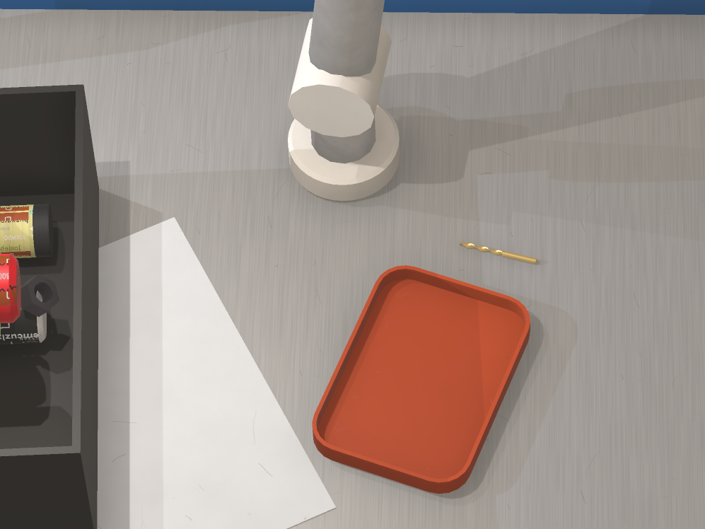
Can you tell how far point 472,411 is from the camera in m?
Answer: Roughly 3.47 m from the viewpoint.
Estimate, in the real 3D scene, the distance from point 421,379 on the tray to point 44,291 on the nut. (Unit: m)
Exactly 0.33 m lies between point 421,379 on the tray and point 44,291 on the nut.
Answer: It comes to 0.33 m.
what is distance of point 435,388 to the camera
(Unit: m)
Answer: The camera is 3.18 m from point 435,388.
